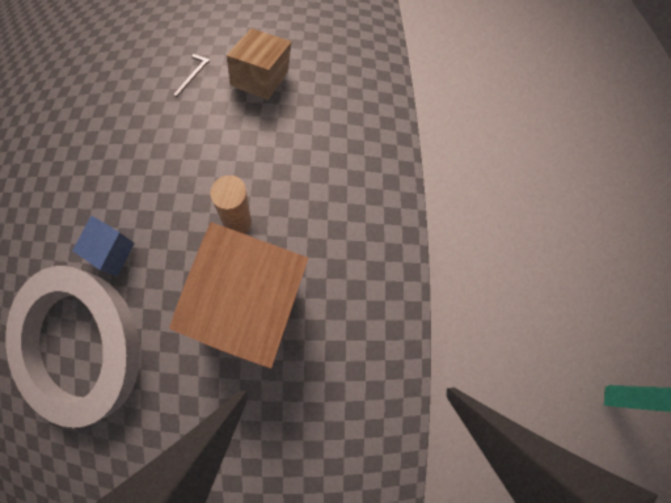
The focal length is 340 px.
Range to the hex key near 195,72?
25.1 centimeters
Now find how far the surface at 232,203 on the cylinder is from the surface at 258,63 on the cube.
12.4 centimeters
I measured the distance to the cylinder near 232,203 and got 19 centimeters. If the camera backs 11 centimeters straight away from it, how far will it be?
30 centimeters
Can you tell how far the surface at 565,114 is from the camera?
129.7 centimeters
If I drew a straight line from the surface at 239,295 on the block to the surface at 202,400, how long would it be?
11.1 centimeters
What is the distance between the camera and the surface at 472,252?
100.8 centimeters
